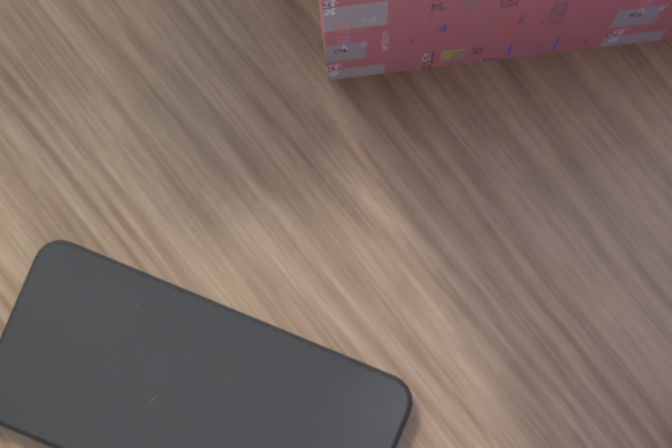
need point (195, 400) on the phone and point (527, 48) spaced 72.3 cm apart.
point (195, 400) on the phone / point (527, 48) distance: 17.6 cm
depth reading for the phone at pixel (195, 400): 75.5 cm
